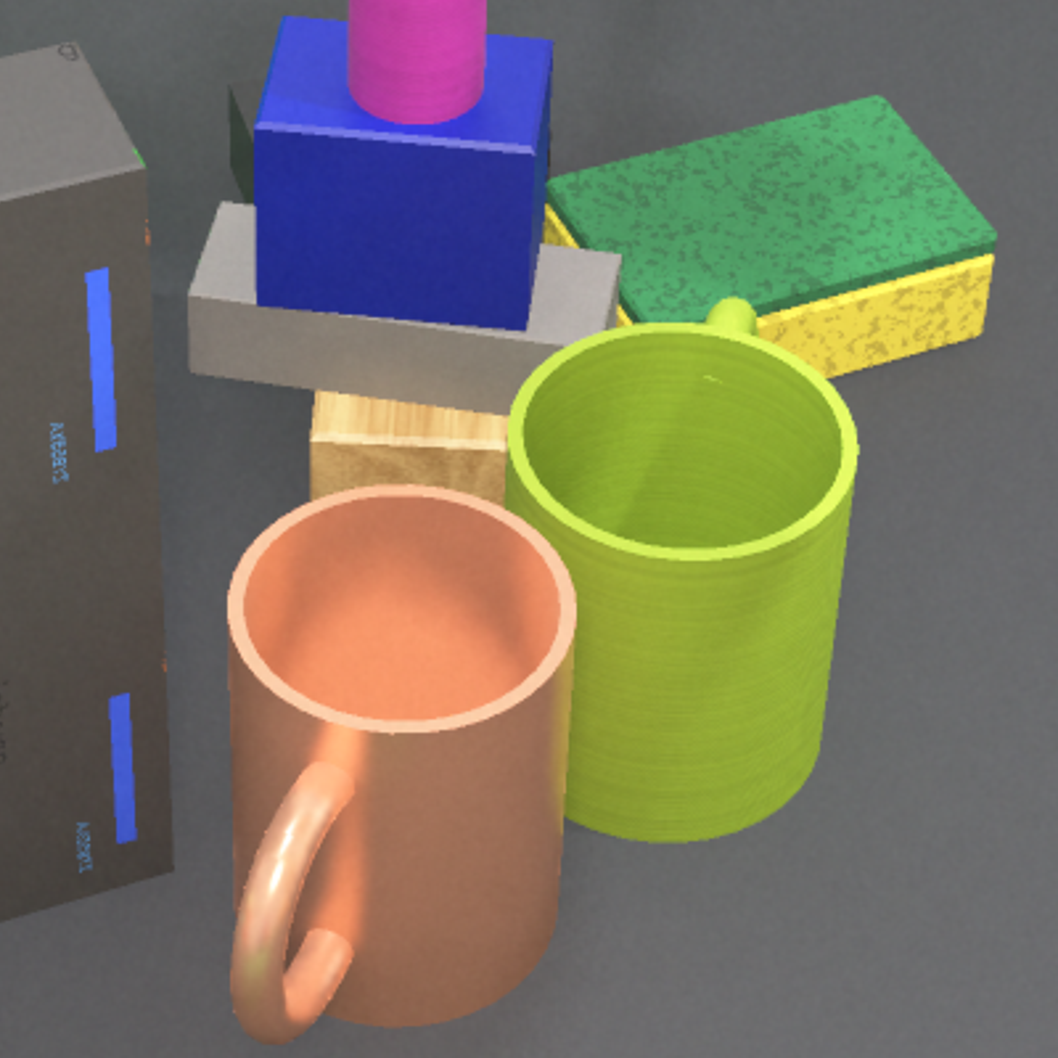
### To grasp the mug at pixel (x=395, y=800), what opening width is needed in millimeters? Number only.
63

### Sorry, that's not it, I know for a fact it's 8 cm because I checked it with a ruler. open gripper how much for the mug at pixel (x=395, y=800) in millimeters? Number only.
80

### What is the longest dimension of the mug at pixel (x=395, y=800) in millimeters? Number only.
134

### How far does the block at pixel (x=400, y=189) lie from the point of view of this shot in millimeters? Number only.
1010

